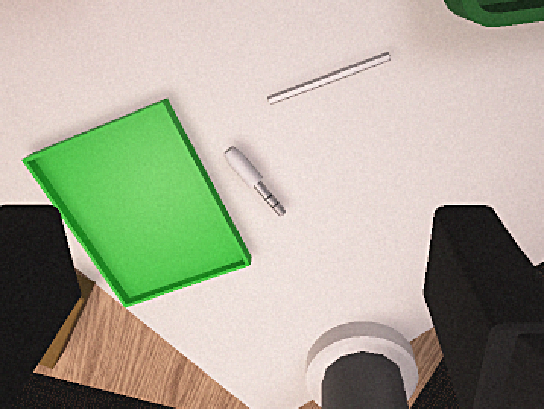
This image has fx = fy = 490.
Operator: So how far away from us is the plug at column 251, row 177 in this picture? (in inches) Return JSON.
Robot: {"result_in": 13}
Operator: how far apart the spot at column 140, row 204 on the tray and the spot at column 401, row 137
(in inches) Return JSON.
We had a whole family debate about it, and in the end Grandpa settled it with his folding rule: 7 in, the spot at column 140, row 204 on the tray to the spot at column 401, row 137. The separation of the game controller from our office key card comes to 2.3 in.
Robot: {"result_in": 7}
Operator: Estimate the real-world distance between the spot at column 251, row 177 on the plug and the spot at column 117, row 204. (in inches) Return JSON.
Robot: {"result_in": 4}
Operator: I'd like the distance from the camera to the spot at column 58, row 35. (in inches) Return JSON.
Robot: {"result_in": 12}
